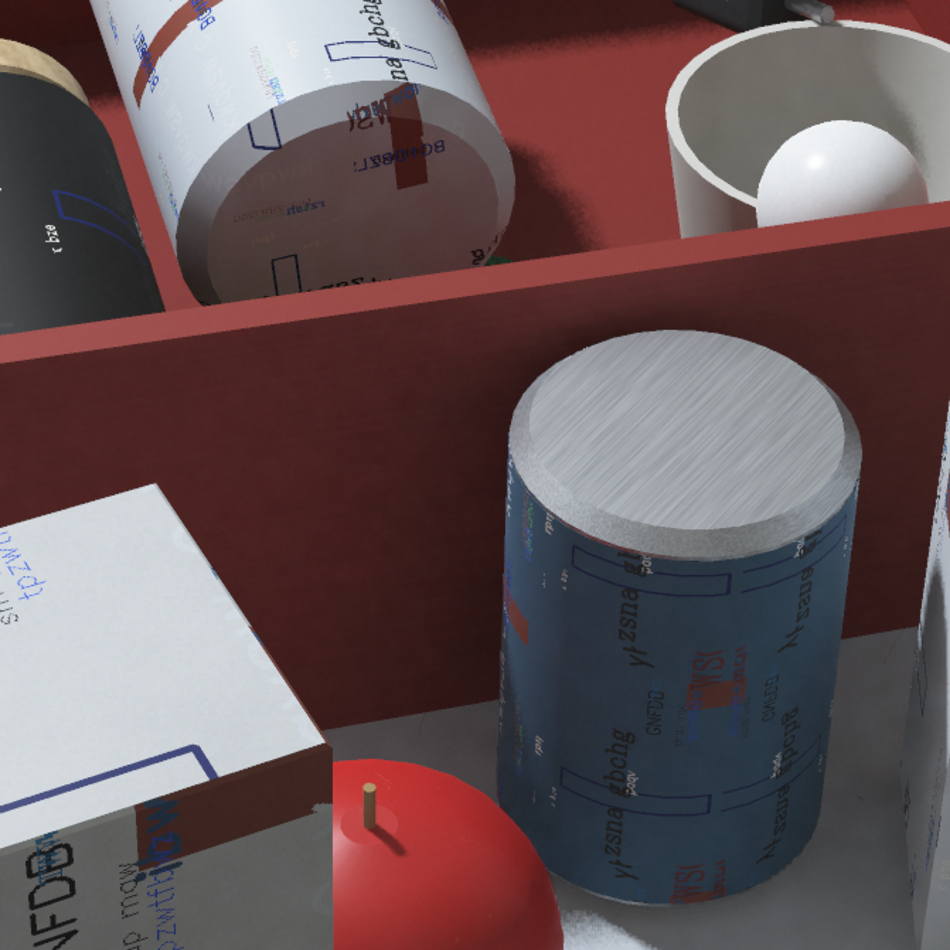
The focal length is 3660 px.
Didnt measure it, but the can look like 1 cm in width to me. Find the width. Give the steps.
Depth ~ 77.9 cm
Opposite edges: (503, 599), (839, 637)
Span in pixels = sqrt((839 - 503)**2 + (637 - 599)**2) = 338 px
Actual span = depth * span in pixels / focal length = 77.9 * 338 / 3660 = 7.2 cm
